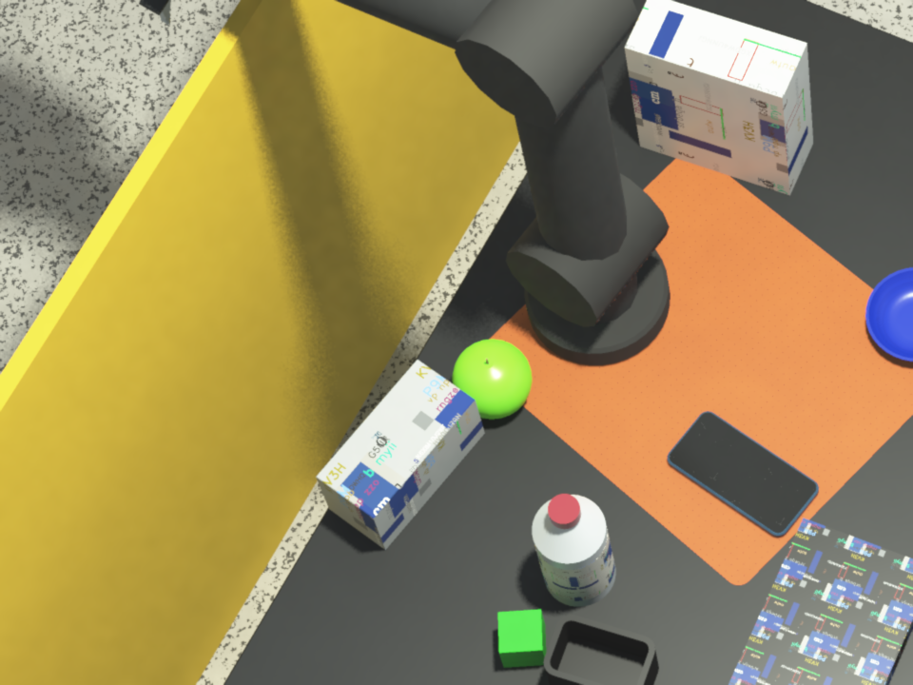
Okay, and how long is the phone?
Approx. 0.5 ft.
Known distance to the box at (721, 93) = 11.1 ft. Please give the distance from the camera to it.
11.1 ft.
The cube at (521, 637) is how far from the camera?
Approx. 10.8 ft.
